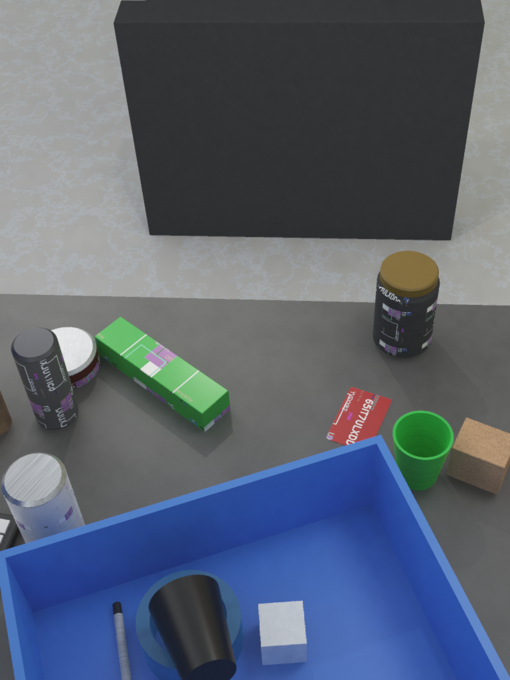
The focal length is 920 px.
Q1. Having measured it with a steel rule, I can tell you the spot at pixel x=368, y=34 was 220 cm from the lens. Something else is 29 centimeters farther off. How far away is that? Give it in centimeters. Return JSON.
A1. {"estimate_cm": 249}

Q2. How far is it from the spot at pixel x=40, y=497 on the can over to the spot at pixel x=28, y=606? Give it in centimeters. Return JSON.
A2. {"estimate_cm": 12.2}

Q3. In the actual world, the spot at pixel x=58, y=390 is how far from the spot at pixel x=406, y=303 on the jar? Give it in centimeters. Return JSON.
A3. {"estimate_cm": 43.1}

